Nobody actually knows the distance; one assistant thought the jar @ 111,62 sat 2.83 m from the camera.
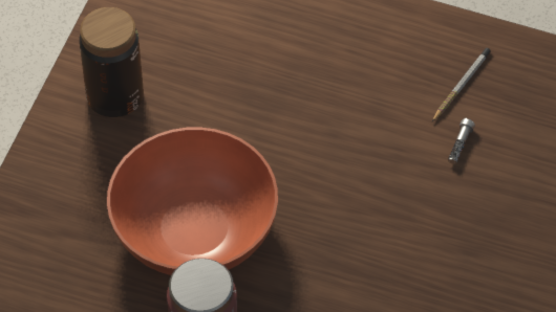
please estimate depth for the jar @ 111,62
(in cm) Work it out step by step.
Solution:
Actual span ≈ 6.1 cm
Edges: (82, 65), (140, 58)
Span in pixels = √((140 - 82)² + (65 - 58)²) = 58 px
Focal length ≈ 2410 px
Distance from the camera = focal length × actual span / span in pixels = 2410 × 6.1 / 58 = 253.5 cm
